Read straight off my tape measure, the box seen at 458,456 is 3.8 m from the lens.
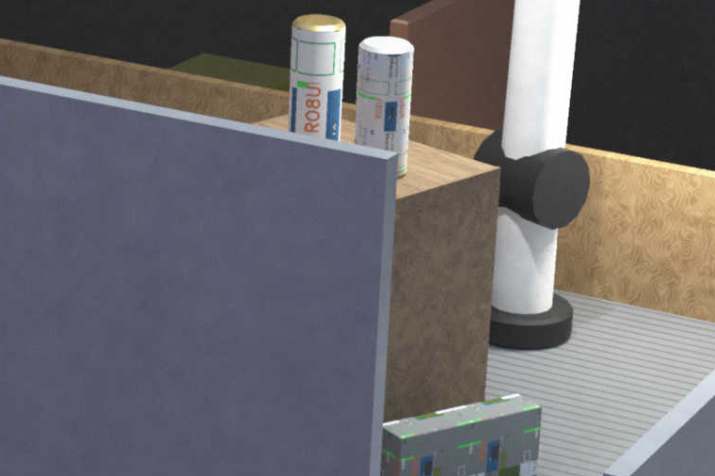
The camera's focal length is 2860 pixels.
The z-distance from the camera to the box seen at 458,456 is 3.8 m.
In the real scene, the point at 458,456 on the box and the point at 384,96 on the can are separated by 0.5 m, point to point.
